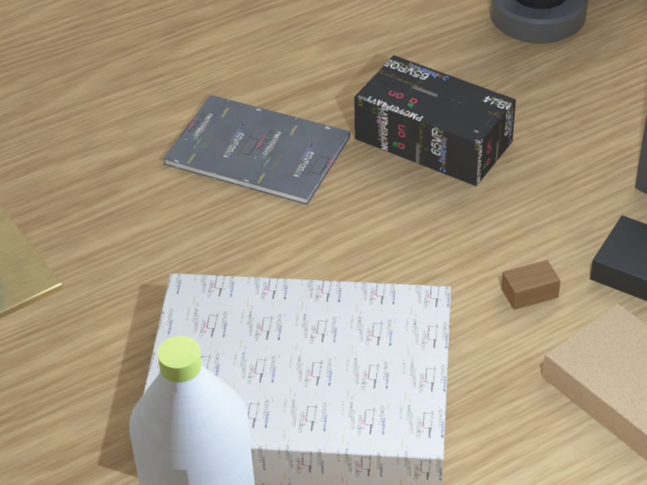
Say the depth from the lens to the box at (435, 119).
1.64 m
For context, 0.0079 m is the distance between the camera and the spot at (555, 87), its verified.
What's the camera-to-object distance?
0.0079 m can't be right. It looks like about 1.77 m.
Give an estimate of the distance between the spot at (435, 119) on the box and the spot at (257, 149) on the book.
0.2 m
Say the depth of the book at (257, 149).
1.69 m
